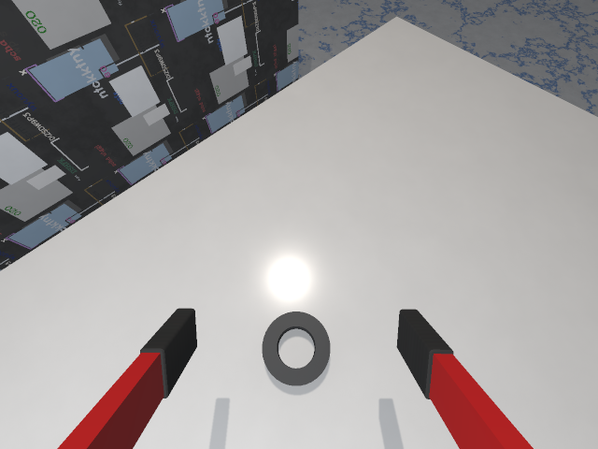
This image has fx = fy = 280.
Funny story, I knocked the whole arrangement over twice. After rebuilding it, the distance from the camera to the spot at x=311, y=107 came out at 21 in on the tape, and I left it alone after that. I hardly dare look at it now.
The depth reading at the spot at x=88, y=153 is 28 in.
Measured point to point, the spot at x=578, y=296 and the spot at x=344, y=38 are 110 in apart.
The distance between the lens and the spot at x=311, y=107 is 21 in.
